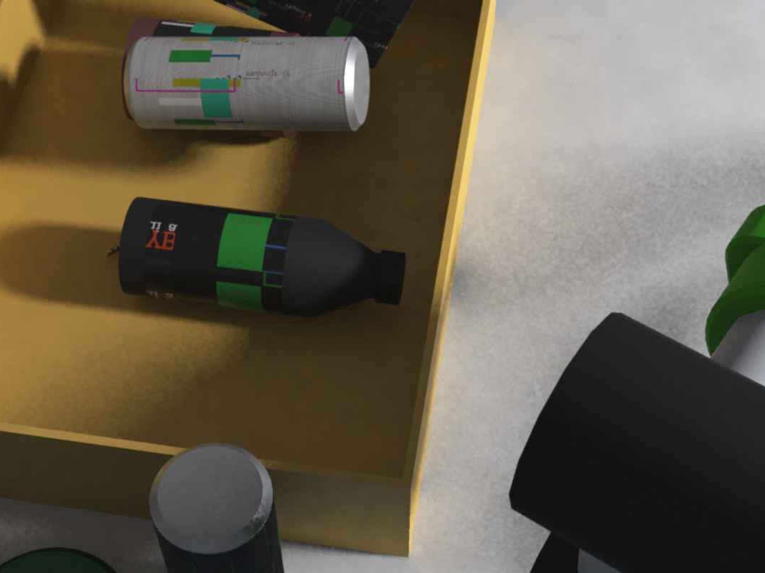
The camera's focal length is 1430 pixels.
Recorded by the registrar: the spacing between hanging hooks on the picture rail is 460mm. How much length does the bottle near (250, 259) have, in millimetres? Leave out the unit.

158

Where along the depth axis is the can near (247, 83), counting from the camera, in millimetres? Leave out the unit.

796

